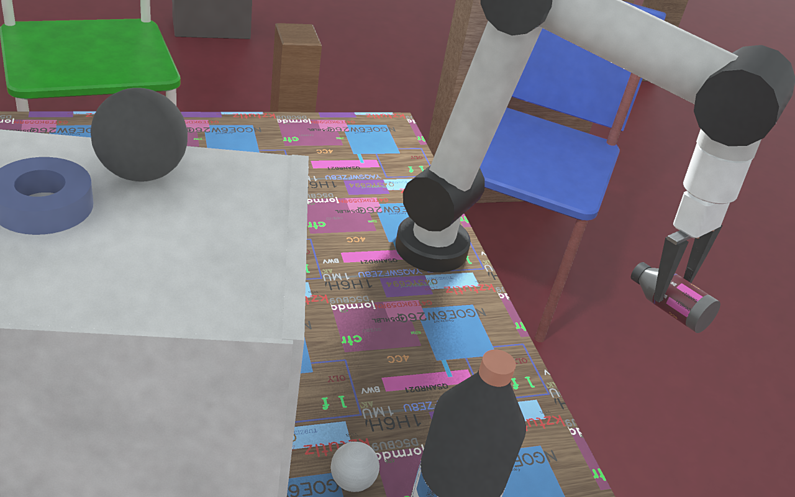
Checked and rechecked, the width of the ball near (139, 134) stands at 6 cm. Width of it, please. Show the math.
True size ~ 6.0 cm, as given
There's nothing to calculate: the width is 6.0 cm.
